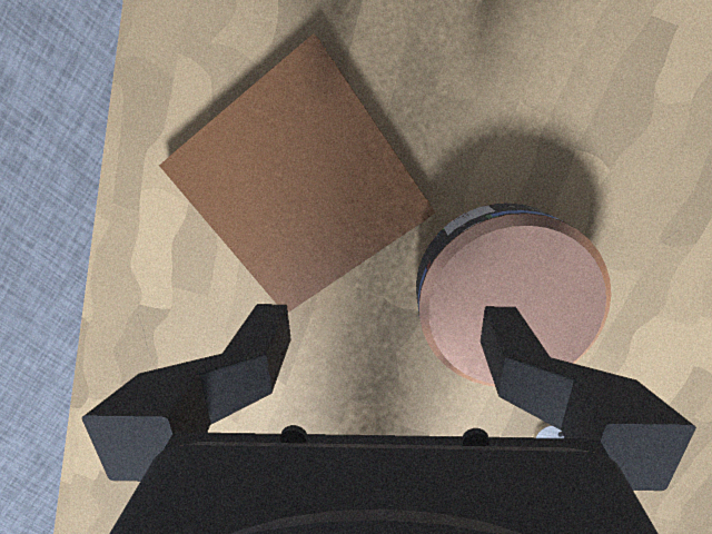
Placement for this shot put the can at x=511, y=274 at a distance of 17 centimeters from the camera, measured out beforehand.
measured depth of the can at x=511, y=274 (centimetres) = 17
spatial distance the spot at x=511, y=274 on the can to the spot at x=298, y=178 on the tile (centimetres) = 10.5
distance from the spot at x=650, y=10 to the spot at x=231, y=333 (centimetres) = 25.1
